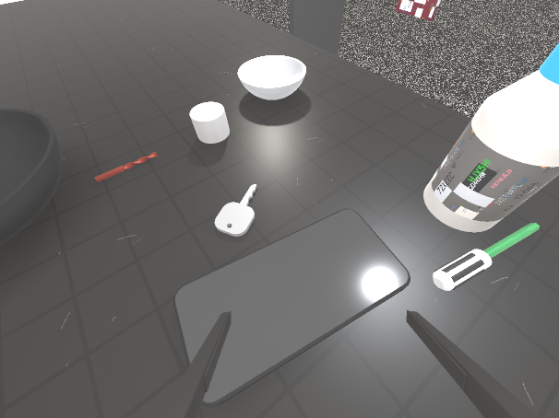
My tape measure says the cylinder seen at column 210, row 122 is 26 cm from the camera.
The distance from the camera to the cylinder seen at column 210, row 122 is 26 cm.
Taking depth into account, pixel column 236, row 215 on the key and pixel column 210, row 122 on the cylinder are 11.4 cm apart.
